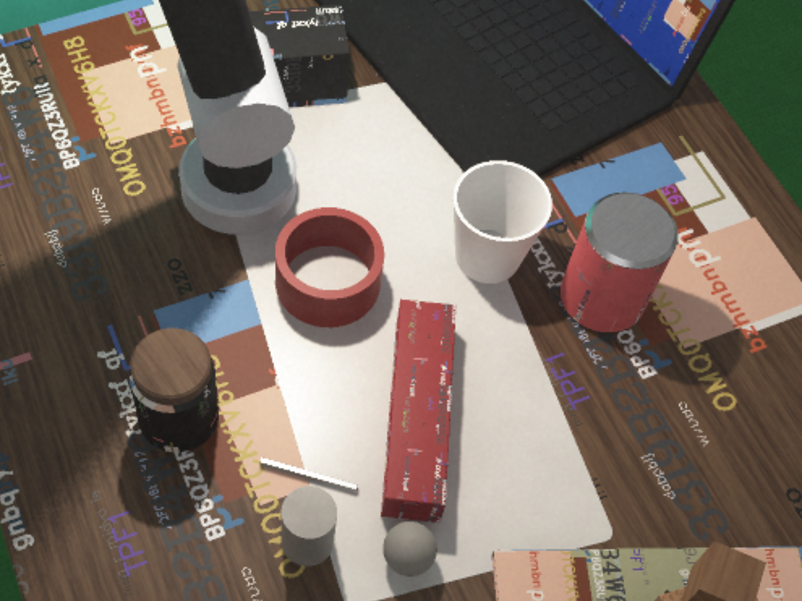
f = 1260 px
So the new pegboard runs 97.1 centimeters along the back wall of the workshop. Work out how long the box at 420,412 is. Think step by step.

Depth ~ 101.0 cm
Edge pixels: (412, 518), (429, 304)
Apparent span = sqrt((429 - 412)**2 + (518 - 304)**2) = 215 px
Real span = depth * apparent span / focal length = 101.0 * 215 / 1260 = 17.2 cm
